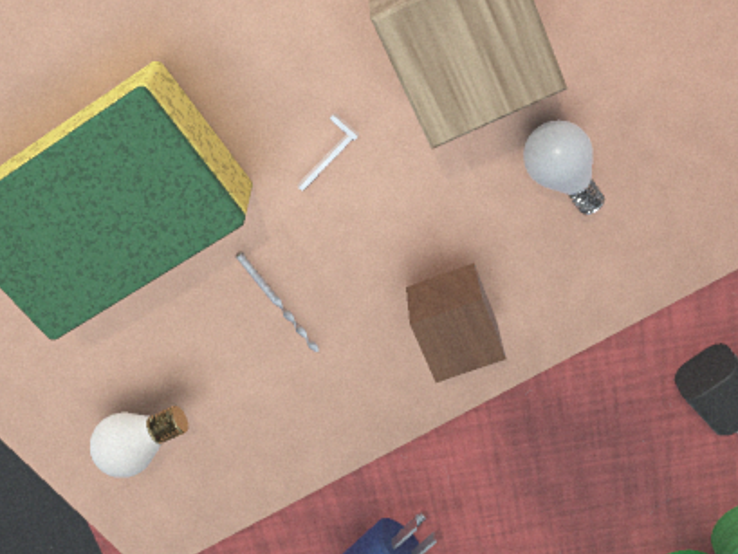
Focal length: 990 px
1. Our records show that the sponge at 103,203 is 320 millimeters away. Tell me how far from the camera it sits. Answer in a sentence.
The depth is 320 millimeters.
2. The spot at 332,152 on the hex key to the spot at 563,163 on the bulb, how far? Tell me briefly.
79 millimeters
